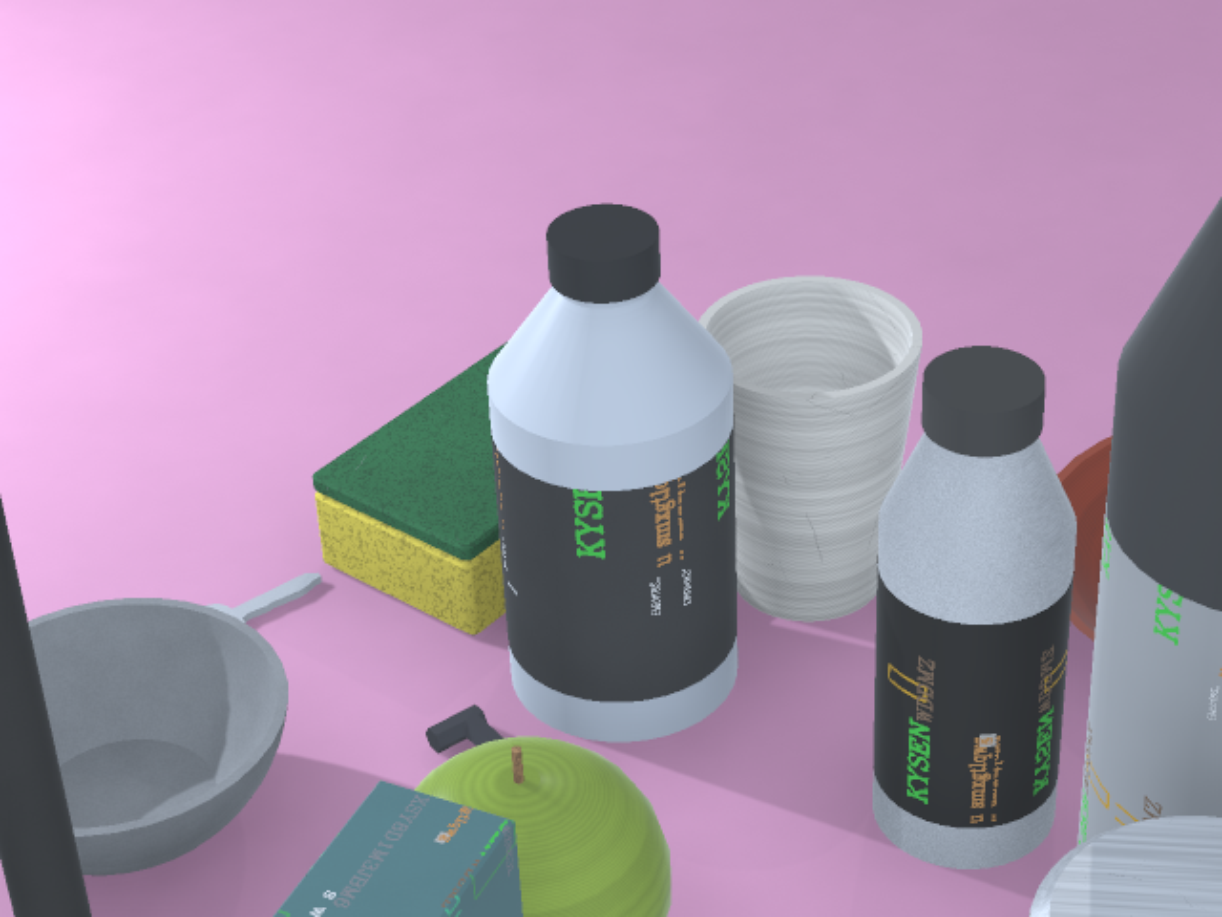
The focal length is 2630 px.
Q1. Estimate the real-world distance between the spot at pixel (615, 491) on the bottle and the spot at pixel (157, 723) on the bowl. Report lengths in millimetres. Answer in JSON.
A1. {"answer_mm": 159}

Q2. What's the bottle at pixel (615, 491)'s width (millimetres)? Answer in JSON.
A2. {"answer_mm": 66}

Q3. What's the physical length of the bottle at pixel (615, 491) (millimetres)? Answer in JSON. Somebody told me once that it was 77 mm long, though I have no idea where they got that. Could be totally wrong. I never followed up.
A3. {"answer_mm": 156}

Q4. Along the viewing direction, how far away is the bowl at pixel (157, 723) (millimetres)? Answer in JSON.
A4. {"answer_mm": 758}

